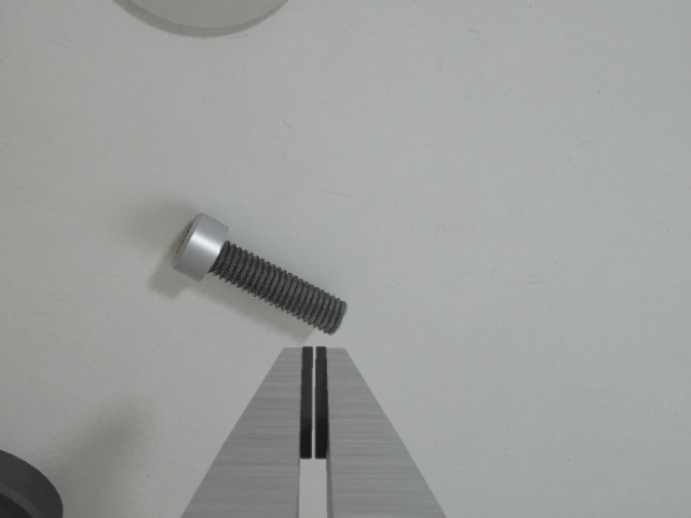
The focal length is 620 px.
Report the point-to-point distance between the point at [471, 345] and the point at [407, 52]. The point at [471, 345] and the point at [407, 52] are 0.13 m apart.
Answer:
The stated value is 0.13 m.
